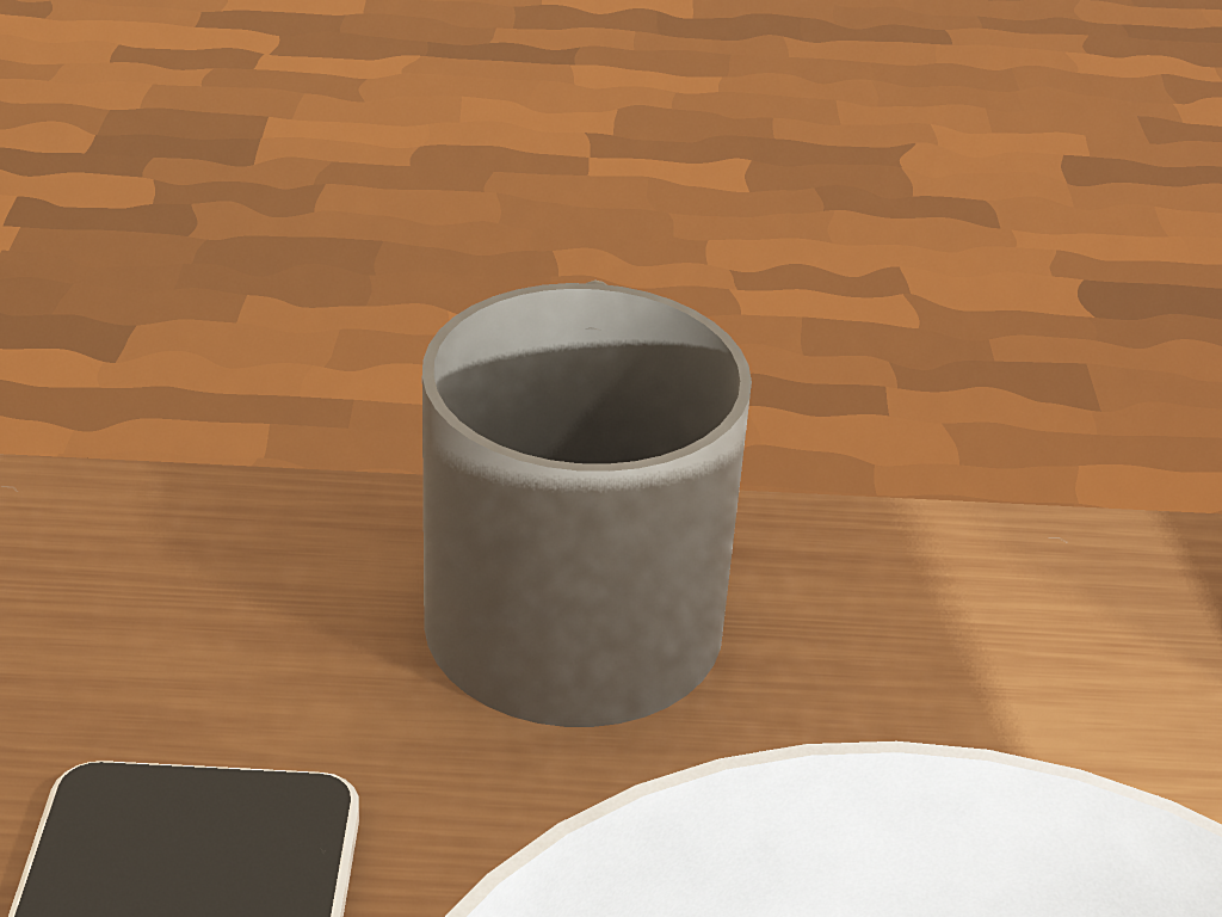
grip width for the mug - 83 mm.
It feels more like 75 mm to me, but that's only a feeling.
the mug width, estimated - 83 mm.
